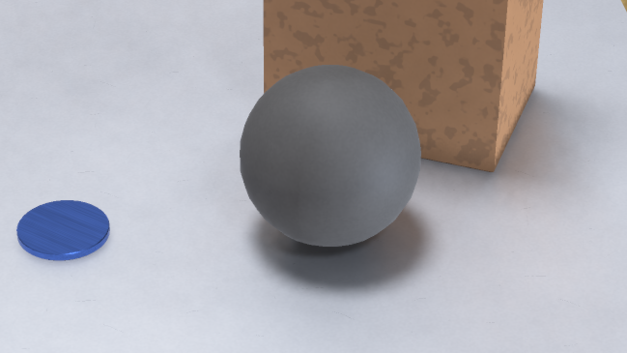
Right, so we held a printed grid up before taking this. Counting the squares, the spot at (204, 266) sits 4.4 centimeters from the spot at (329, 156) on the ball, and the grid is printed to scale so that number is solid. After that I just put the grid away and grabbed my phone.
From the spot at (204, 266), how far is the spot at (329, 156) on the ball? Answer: Measured in 3D, the distance from the spot at (329, 156) on the ball to the spot at (204, 266) is 4.4 centimeters.
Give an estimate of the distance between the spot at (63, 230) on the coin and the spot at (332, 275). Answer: Straight-line distance, the spot at (63, 230) on the coin to the spot at (332, 275): 6.6 centimeters.
